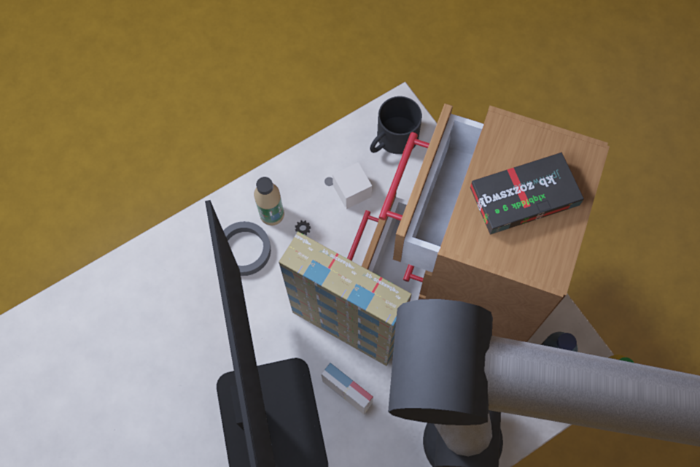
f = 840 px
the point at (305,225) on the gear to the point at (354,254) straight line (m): 0.13
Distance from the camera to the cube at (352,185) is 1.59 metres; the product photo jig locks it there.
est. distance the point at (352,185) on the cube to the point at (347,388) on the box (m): 0.39
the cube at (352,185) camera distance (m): 1.59
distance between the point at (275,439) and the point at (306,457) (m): 0.06
